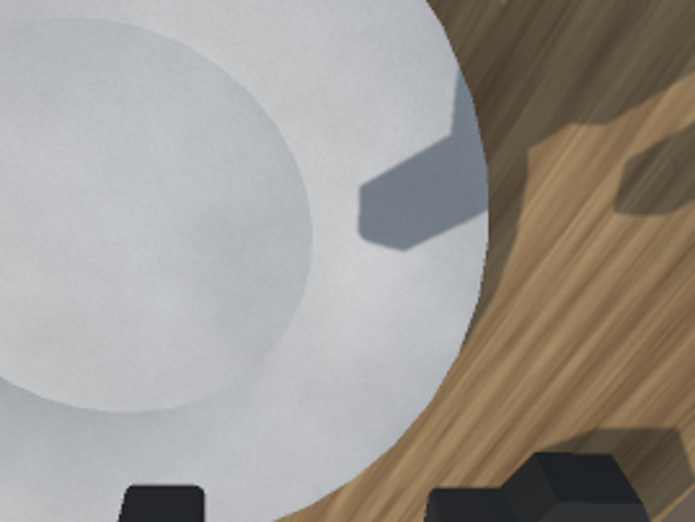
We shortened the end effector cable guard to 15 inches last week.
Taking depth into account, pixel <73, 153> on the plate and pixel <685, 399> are 7 inches apart.
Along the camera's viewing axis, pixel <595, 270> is 7 inches out.
